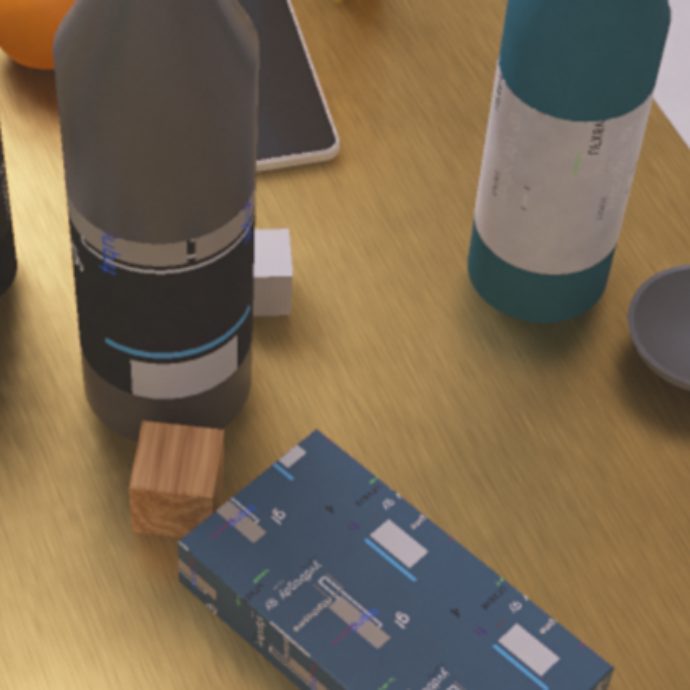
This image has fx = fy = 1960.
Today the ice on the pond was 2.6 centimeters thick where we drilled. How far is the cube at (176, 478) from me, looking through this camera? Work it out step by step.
True size ≈ 4.3 cm
Endpoints: (132, 475), (221, 485)
Apparent size = √((221 - 132)² + (485 - 475)²) = 90 px
Depth = focal length · true size / apparent size = 1960 · 4.3 / 90 = 93.6 cm
